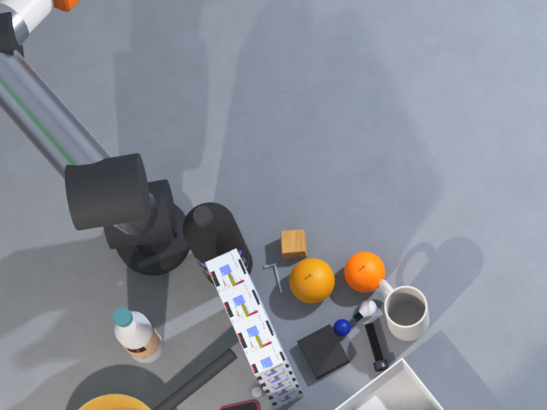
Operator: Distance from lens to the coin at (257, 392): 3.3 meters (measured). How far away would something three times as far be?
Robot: 9.9 meters
